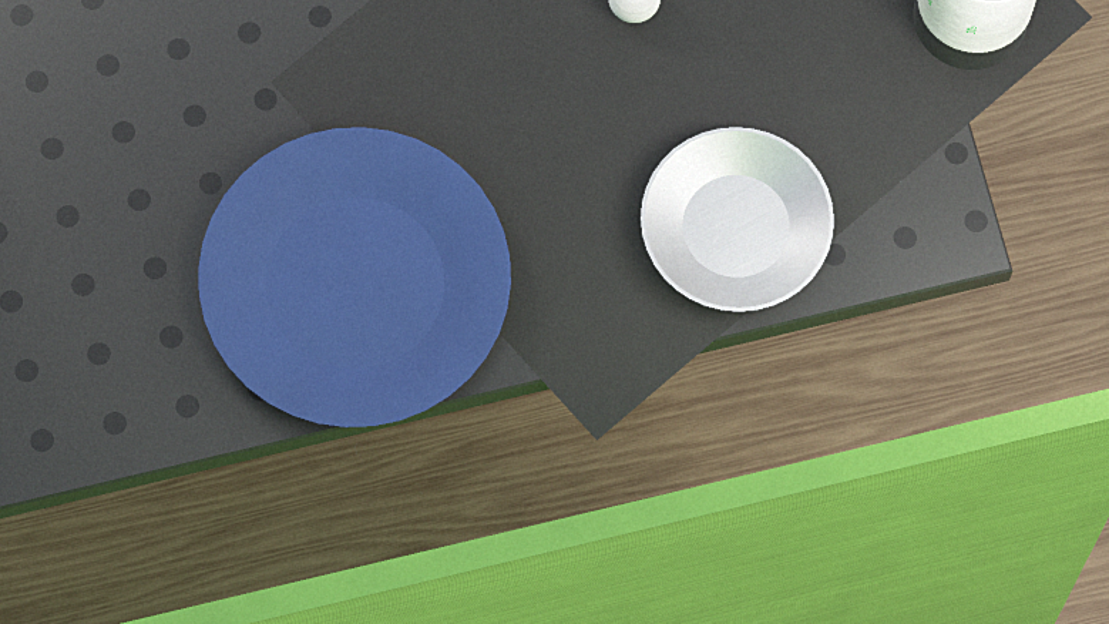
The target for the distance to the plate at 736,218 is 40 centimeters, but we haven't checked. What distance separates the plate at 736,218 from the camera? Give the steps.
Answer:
Real span ≈ 14.3 cm
Opposite edges: (670, 152), (803, 285)
Apparent span = √((803 − 670)² + (285 − 152)²) = 188 px
Focal length ≈ 4890 px
Distance from the camera = focal length × real span / apparent span = 4890 × 14.3 / 188 = 372.0 cm
